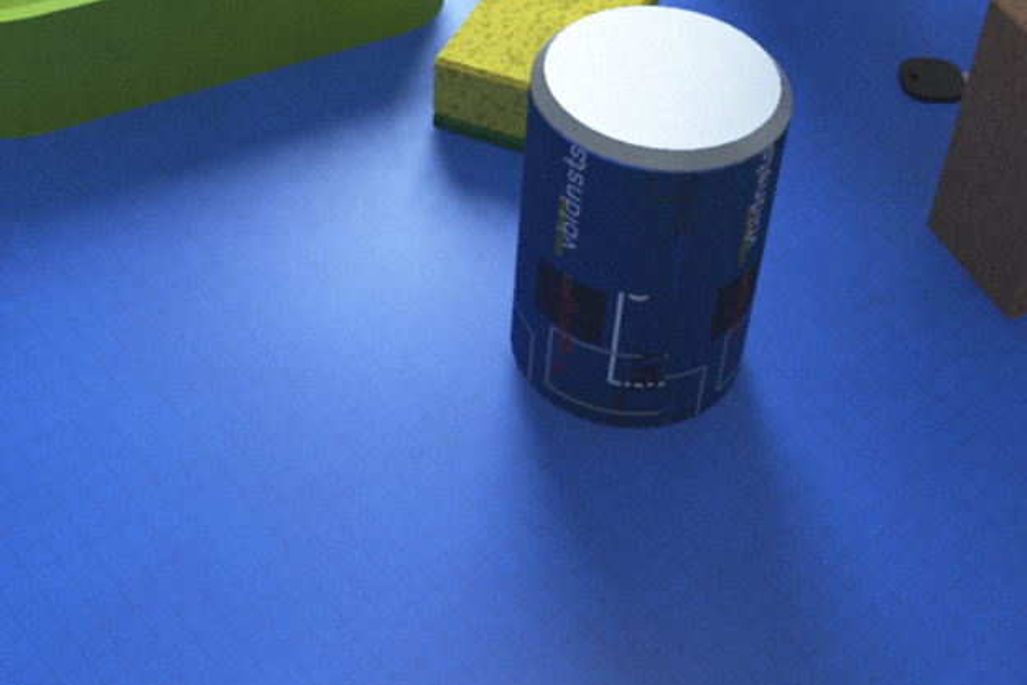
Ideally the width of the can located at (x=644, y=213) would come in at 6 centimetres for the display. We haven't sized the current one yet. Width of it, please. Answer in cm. 7 centimetres
